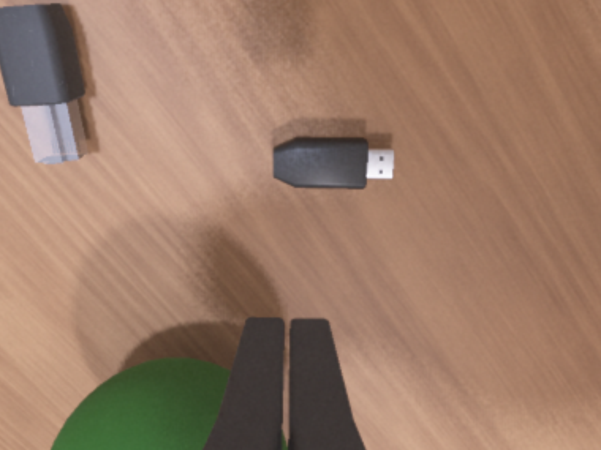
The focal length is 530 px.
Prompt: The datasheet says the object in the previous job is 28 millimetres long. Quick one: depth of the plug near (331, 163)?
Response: Its depth is about 137 millimetres.

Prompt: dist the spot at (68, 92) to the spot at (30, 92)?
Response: Around 9 millimetres, point to point.

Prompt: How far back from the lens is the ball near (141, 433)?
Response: Looks like 123 millimetres.

